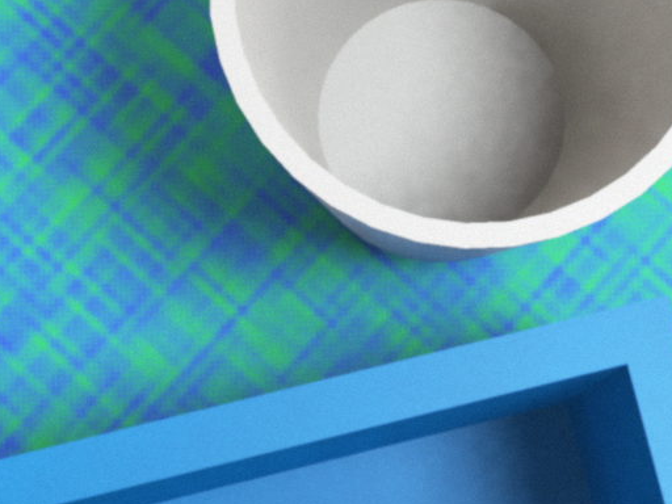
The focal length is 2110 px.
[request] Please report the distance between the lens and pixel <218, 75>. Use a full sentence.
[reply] Pixel <218, 75> sits 0.35 m from the camera.
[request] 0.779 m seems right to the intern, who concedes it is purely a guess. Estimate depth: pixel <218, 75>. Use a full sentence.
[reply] The depth of pixel <218, 75> is 0.35 m.
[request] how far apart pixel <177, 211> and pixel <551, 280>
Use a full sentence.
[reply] As the crow flies, pixel <177, 211> to pixel <551, 280> is 0.062 m.
